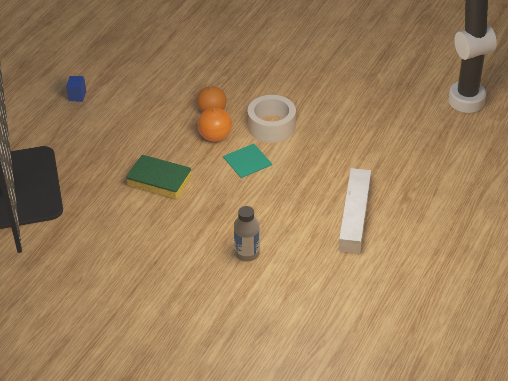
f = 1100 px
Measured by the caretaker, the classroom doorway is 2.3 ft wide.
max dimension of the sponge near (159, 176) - 0.4 ft
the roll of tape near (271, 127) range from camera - 7.7 ft
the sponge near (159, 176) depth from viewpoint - 7.5 ft
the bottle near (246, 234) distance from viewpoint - 6.8 ft
